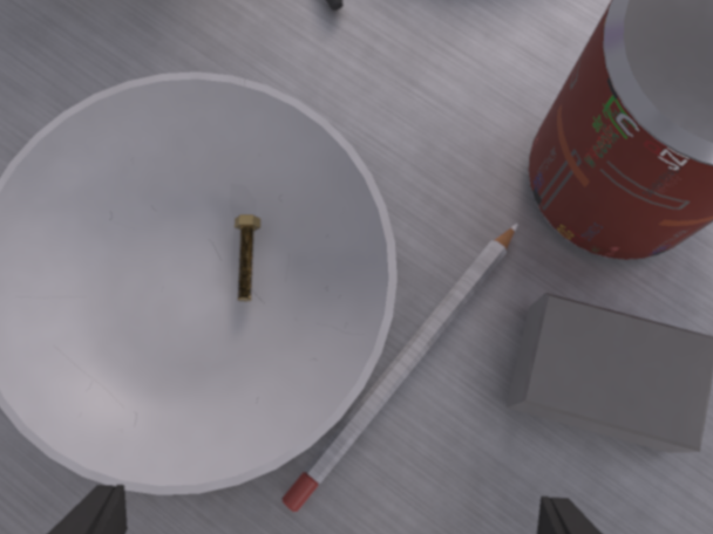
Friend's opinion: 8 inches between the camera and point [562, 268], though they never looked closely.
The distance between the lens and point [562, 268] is 13 inches.
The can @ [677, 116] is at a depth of 9 inches.
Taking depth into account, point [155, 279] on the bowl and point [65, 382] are 2 inches apart.
